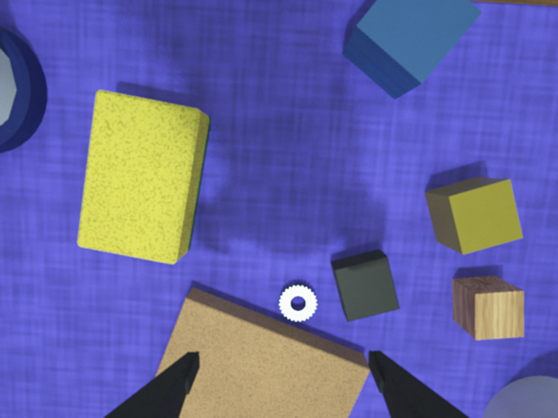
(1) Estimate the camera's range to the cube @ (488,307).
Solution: 23.3 cm
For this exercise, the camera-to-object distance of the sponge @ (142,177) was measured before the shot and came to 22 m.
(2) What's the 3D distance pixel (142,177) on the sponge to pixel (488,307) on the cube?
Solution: 23.8 cm
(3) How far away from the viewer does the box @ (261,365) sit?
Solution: 24.9 cm
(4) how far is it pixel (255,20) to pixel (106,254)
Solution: 19.9 cm
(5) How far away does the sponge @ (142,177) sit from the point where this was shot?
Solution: Roughly 22 cm. The 22 m figure must have the wrong number or unit.
